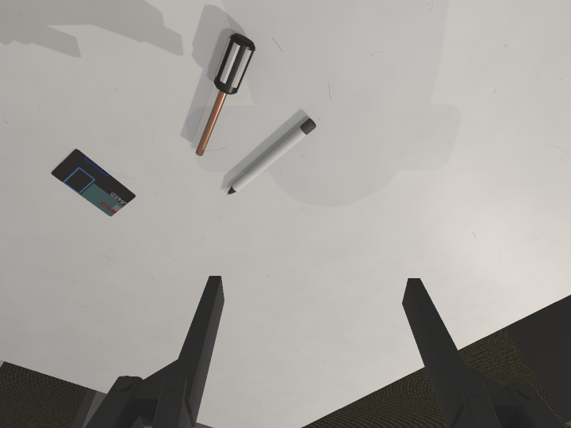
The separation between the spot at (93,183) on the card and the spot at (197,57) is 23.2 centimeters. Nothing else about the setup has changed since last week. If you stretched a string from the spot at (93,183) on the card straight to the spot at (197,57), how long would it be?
23.2 centimeters
